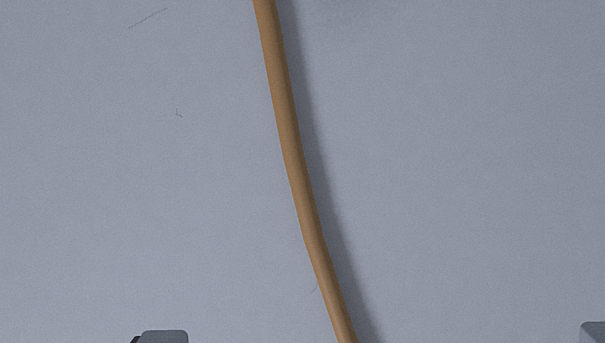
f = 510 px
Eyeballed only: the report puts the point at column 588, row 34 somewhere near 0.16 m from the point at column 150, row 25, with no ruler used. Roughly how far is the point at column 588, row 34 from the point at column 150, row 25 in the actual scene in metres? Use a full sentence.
The straight-line distance between the point at column 588, row 34 and the point at column 150, row 25 is 0.123 m.

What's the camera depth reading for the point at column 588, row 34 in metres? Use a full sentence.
The point at column 588, row 34 sits 0.144 m from the camera.

